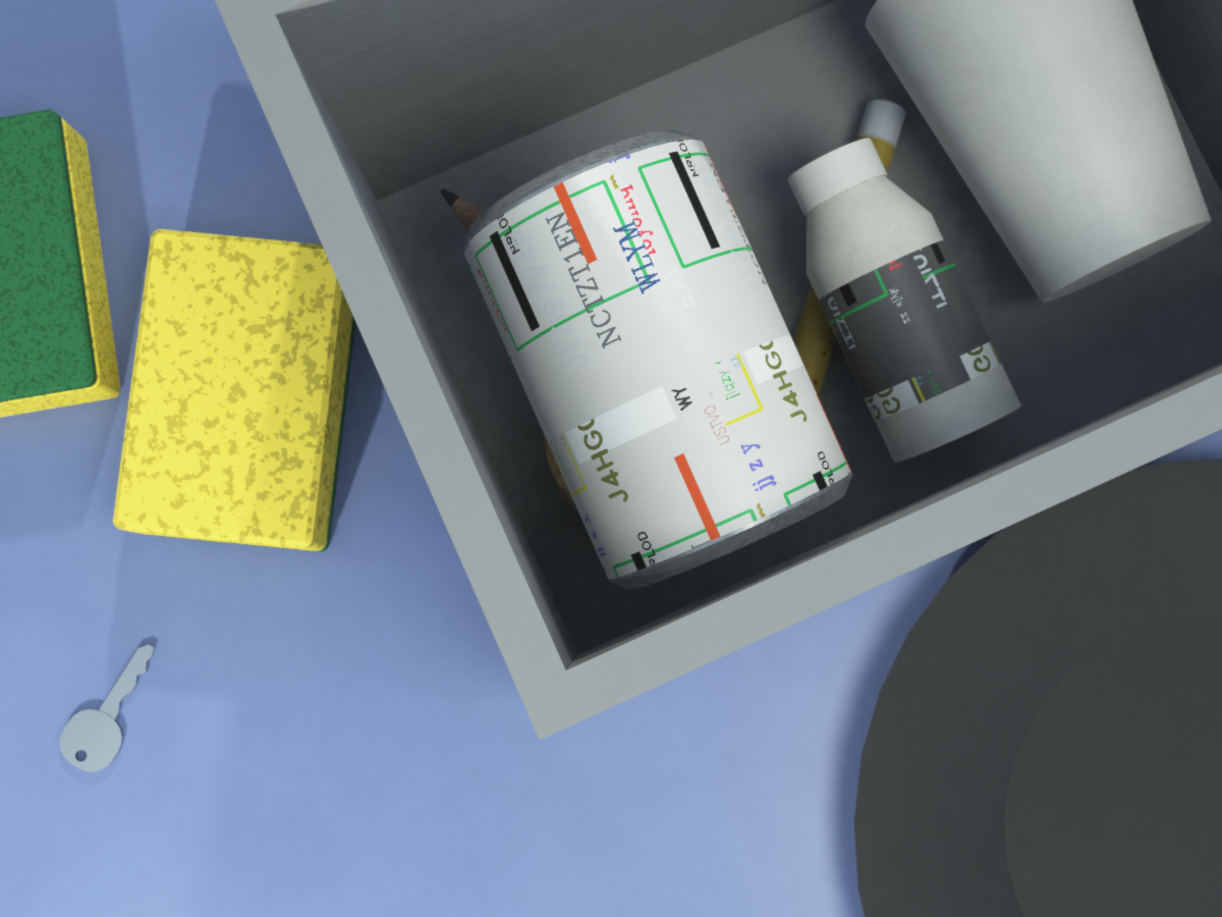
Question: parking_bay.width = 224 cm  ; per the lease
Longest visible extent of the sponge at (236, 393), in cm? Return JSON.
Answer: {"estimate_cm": 10.1}

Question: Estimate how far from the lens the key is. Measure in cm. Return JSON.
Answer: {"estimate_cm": 52.1}

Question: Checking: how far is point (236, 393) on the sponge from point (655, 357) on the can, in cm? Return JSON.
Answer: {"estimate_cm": 17.4}

